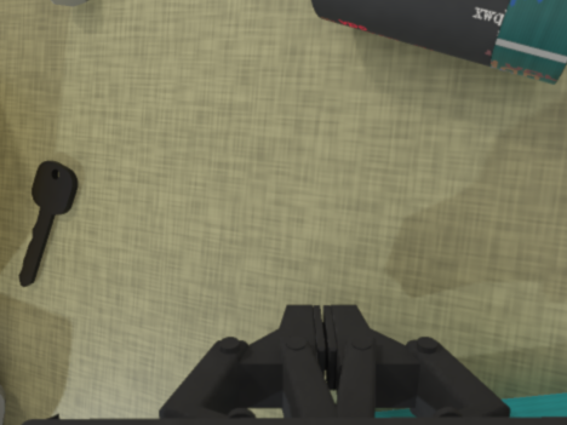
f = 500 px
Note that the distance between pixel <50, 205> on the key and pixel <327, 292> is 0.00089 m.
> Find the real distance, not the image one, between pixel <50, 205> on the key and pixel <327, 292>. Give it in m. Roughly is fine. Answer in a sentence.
About 0.11 m, going by the photo. Is 0.00089 m a typo?
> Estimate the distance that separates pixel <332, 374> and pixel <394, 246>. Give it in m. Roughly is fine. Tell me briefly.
Approximately 0.04 m.
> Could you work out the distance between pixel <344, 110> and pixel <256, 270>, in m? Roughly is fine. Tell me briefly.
0.06 m
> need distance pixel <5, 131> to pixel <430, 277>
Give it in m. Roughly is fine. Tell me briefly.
About 0.17 m, straight-line.
